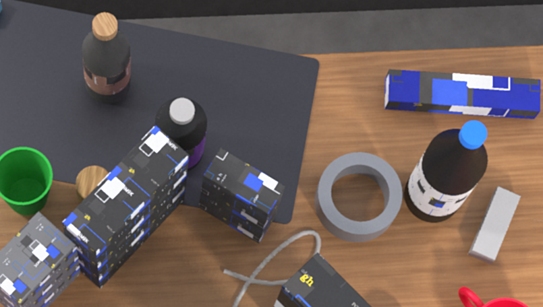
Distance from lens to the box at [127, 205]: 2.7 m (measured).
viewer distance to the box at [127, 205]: 2.7 m
